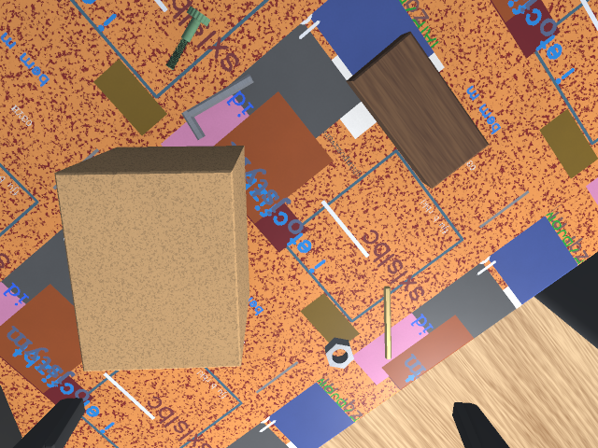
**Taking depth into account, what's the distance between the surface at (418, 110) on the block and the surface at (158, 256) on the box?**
5.9 in.

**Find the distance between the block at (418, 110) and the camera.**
10.1 in.

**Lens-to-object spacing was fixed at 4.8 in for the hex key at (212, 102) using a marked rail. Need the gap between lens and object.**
4.8 in.

